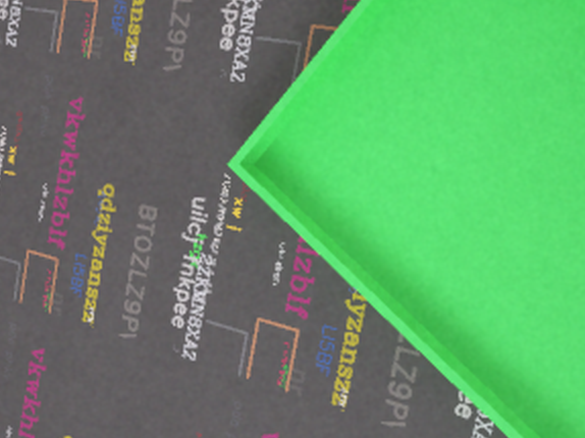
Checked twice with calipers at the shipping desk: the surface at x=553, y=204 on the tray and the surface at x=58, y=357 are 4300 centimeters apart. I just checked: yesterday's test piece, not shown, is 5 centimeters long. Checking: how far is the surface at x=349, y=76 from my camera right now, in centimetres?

roughly 32 centimeters

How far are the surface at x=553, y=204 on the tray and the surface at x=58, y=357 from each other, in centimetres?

4300 centimeters can't be right. It looks like about 30 centimeters.

